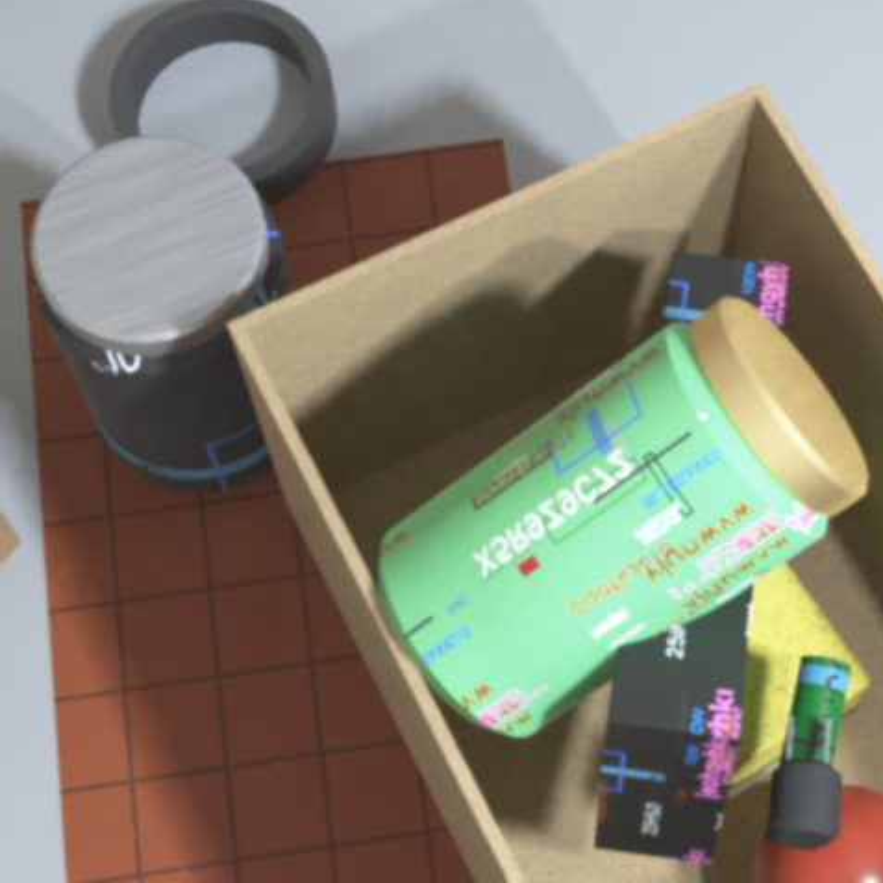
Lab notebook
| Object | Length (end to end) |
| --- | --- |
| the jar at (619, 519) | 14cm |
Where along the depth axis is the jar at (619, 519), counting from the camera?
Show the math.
Real size ≈ 14.0 cm, as given
Endpoints: (418, 670), (817, 377)
Size in the image = √((817 − 418)² + (670 − 377)²) = 495 px
Focal length ≈ 2290 px
Depth = focal length × real size ÷ size in the image = 2290 × 14.0 ÷ 495 = 64.8 cm
